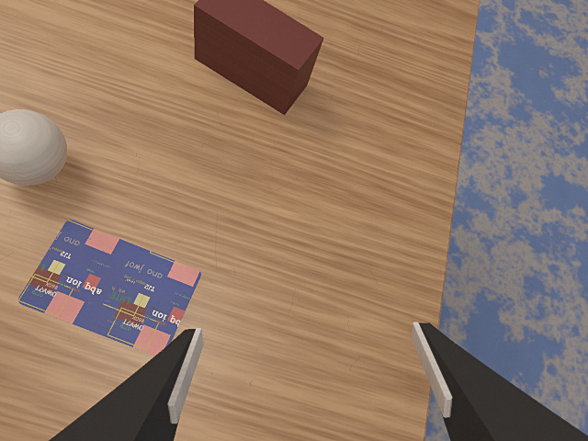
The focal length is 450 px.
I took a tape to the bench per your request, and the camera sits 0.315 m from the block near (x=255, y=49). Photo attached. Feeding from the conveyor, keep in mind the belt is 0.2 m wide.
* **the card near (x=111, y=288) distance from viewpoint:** 0.285 m
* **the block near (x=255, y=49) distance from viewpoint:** 0.315 m
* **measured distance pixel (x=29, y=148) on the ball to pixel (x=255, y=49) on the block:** 0.159 m
